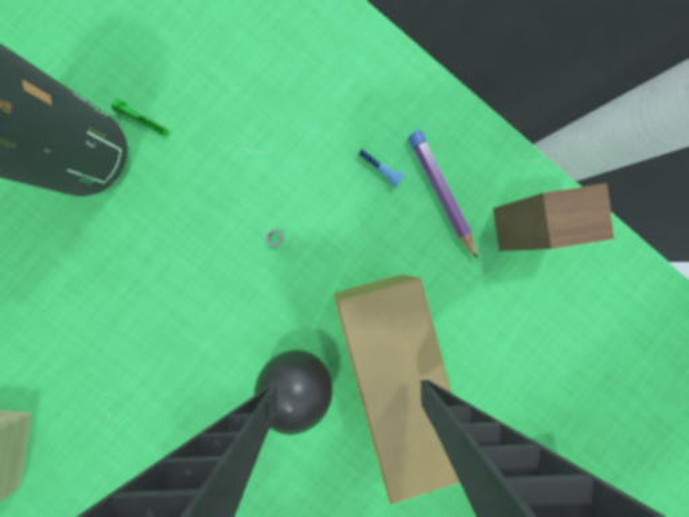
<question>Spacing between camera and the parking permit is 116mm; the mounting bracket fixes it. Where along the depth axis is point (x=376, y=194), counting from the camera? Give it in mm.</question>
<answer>190</answer>
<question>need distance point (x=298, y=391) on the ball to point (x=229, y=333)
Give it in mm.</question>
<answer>64</answer>
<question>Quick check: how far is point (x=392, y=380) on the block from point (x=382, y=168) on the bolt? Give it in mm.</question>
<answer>119</answer>
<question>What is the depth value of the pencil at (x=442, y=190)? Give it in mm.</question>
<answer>183</answer>
